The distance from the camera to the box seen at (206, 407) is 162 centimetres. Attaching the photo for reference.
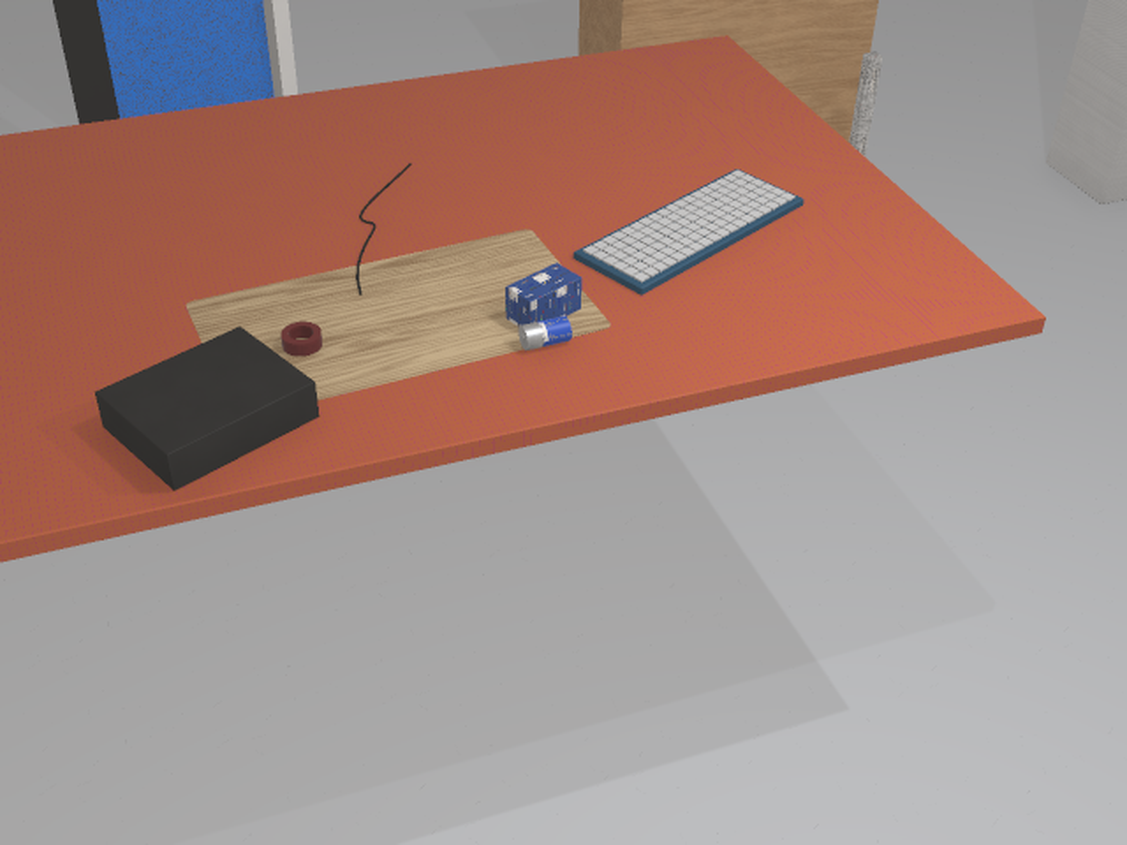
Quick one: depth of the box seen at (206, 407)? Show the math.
Depth = 162.0 cm (your figure)
No estimate is needed, so the answer is 162.0 cm.
